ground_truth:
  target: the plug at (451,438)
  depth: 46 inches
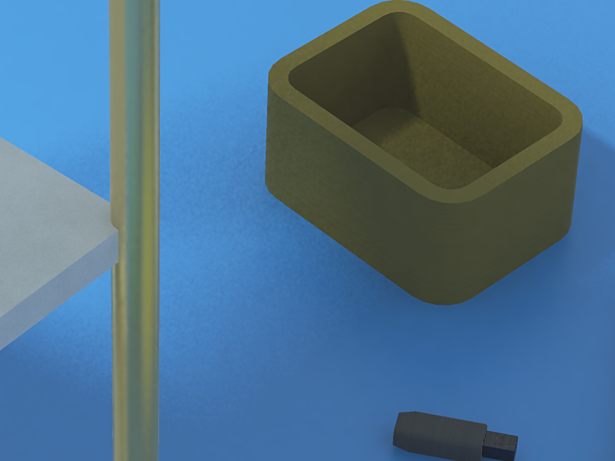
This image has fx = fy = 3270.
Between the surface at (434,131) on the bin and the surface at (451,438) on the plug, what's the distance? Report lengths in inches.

7.1

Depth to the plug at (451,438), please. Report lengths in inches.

46

